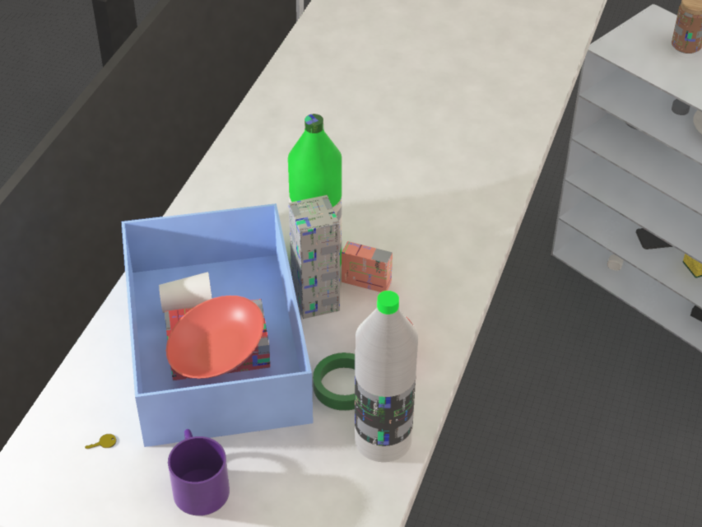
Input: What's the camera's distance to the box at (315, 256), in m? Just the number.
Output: 2
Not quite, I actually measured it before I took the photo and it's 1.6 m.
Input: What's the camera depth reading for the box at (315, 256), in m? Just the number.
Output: 1.6
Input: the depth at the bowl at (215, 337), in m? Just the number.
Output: 1.57
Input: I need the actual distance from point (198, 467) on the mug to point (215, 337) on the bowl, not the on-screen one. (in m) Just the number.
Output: 0.17
